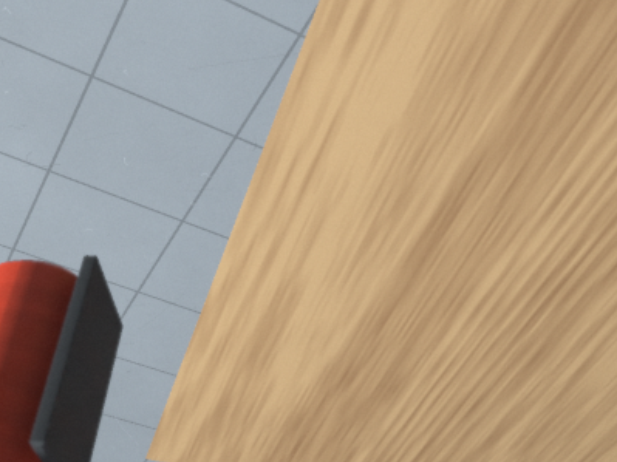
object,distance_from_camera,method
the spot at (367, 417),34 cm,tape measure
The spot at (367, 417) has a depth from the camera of 34 cm.
